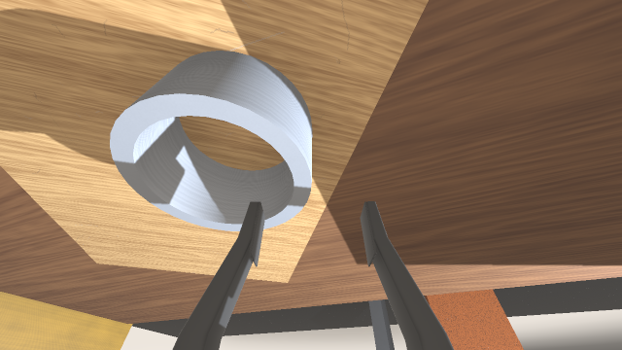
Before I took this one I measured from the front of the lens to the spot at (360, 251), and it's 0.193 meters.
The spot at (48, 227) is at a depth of 0.171 meters.
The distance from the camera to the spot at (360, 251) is 0.193 meters.
